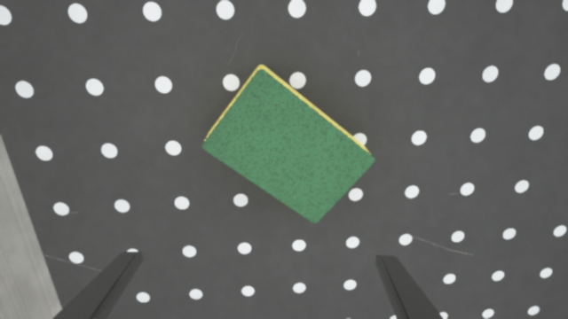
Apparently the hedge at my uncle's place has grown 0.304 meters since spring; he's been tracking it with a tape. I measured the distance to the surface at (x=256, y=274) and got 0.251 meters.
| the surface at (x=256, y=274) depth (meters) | 0.251 |
